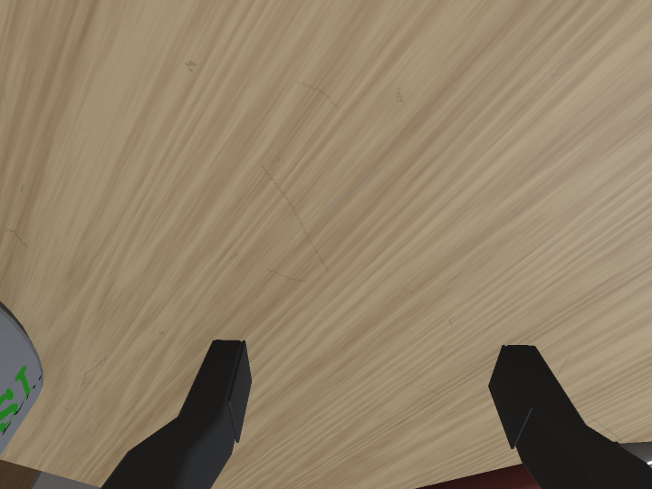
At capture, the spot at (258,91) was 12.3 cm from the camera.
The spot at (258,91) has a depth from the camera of 12.3 cm.
